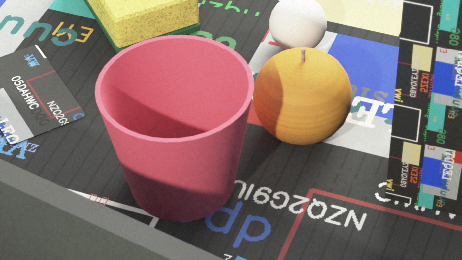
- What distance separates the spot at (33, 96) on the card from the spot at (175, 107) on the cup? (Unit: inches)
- About 4.5 inches
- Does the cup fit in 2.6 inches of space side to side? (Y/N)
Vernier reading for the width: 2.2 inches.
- Y
